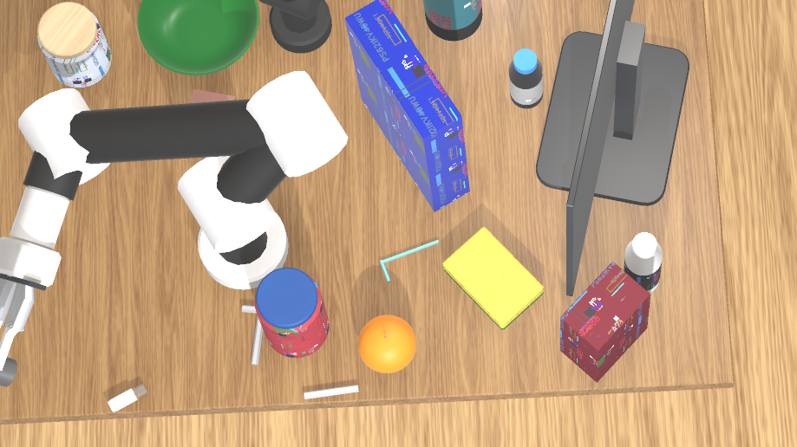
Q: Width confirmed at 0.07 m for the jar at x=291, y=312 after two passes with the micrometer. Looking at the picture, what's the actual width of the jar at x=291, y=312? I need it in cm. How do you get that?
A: Actual size ~ 7.0 cm (your figure)
So the width is 7.0 cm.
